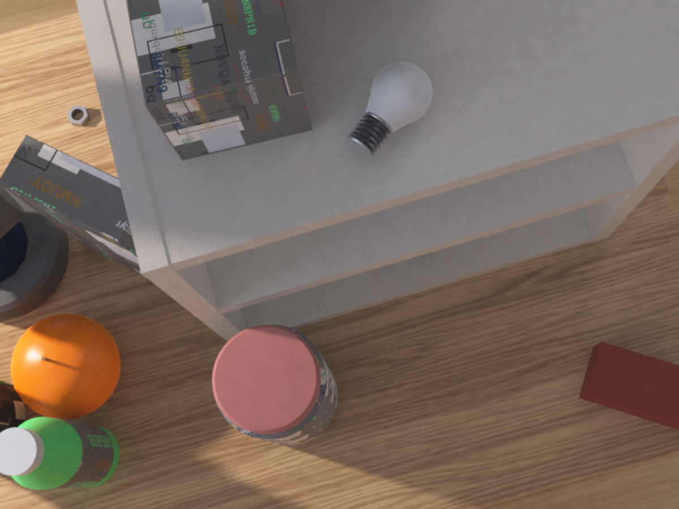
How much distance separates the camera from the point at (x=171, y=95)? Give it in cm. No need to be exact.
roughly 41 cm
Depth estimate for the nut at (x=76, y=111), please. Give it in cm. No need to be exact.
roughly 79 cm
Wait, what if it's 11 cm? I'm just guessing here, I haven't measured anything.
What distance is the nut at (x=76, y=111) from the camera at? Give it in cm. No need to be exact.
roughly 79 cm
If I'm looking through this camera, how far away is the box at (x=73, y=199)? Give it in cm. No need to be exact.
roughly 58 cm
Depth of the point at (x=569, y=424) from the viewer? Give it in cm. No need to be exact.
roughly 71 cm
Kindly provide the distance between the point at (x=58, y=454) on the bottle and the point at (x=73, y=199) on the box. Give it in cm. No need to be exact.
roughly 17 cm
